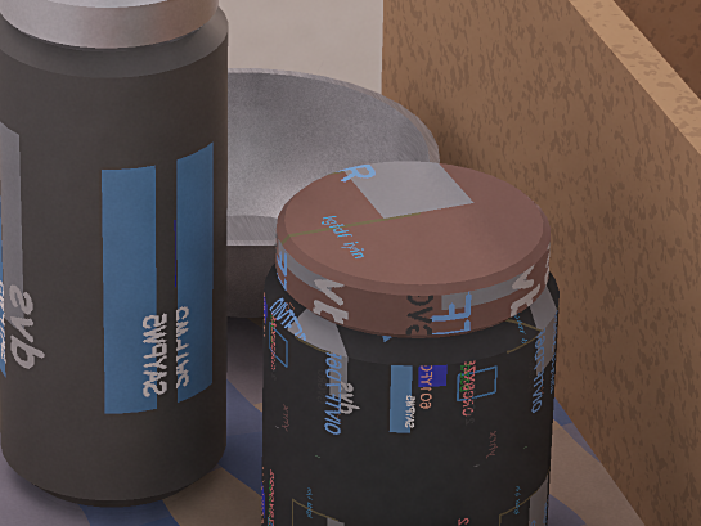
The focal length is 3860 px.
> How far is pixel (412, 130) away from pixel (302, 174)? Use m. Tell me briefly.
0.043m
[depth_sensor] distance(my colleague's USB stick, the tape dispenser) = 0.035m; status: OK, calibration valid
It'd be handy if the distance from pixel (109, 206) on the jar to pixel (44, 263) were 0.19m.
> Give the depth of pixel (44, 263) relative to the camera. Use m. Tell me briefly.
It's roughly 0.986m from the lens.
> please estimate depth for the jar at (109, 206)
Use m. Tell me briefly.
0.973m, roughly.
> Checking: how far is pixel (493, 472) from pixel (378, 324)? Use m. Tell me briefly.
Just about 0.053m.
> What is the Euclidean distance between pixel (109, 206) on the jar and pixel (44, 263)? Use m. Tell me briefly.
Roughly 0.026m in a straight line.
